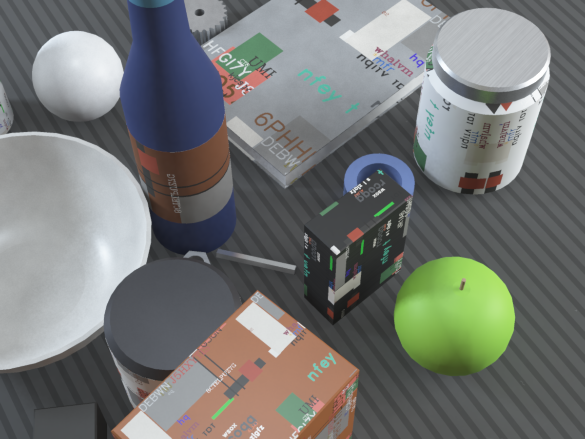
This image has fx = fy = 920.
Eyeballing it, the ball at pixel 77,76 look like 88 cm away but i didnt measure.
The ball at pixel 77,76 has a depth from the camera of 65 cm.
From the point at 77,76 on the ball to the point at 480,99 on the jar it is 28 cm.
